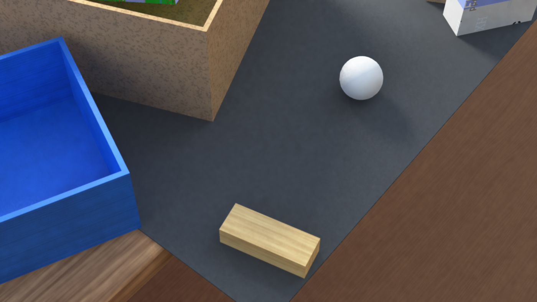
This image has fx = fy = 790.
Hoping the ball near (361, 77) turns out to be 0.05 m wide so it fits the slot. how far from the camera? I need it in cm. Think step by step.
Actual size ≈ 4.2 cm
Edges: (339, 78), (382, 78)
Size in pixels = 382 - 339 = 43 px
Depth = focal length · actual size / size in pixels = 790 · 4.2 / 43 = 77.2 cm
